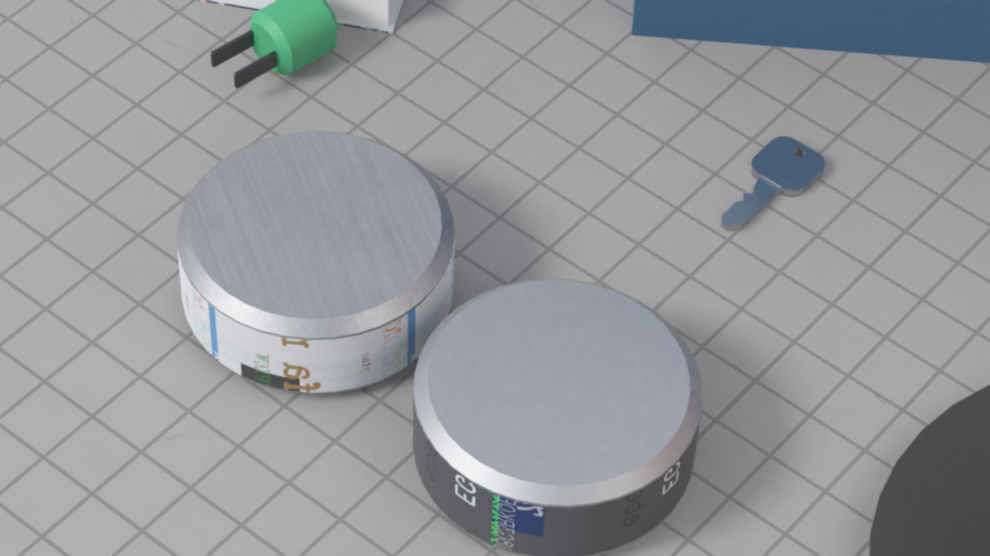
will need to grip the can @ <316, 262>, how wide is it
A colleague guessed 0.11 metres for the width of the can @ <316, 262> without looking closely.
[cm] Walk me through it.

Distance from the camera ≈ 83.2 cm
Edges: (179, 262), (454, 262)
Apparent size = 454 - 179 = 275 px
Focal length ≈ 2740 px
True size = distance from the camera × apparent size / focal length = 83.2 × 275 / 2740 = 8.4 cm
